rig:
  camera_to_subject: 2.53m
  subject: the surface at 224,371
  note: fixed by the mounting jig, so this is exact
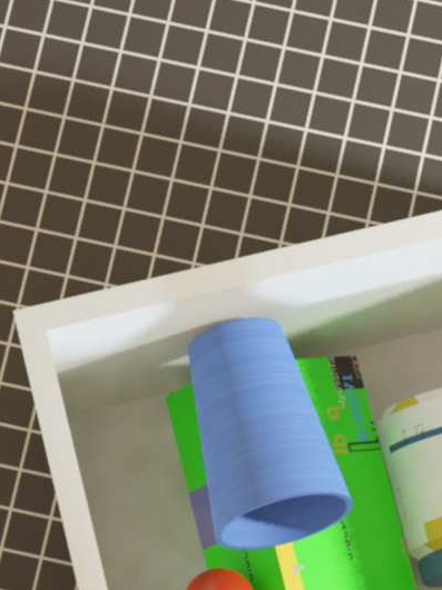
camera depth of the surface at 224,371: 2.53m
